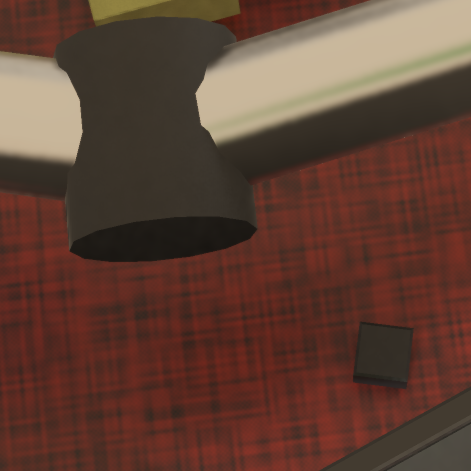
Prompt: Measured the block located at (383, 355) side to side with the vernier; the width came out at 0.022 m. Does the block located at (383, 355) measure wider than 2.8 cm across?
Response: Nope.

